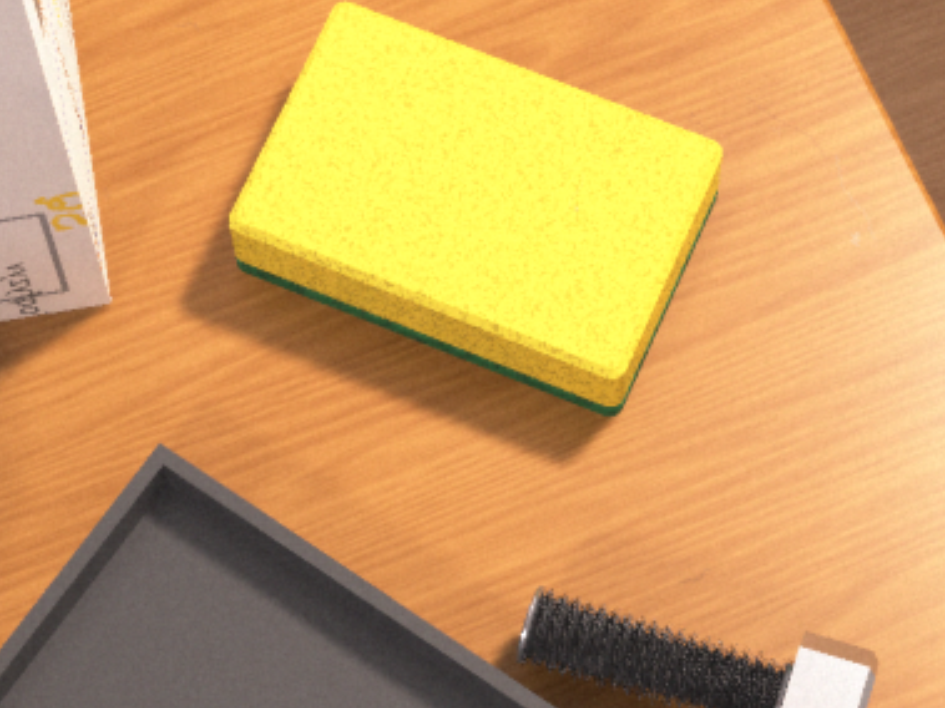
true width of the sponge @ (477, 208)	7.2 centimetres.
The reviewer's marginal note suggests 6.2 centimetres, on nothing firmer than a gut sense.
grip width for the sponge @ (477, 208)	7.2 centimetres.
